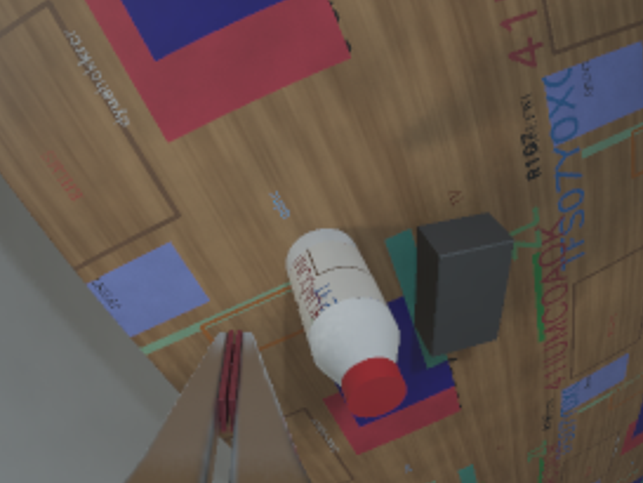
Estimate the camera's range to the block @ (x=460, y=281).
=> 32.4 cm
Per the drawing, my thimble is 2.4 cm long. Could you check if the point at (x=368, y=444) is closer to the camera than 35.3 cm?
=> No
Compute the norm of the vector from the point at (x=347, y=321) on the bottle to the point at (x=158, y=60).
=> 16.5 cm
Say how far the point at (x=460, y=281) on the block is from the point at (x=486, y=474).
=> 37.2 cm
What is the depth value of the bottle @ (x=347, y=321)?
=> 25.4 cm
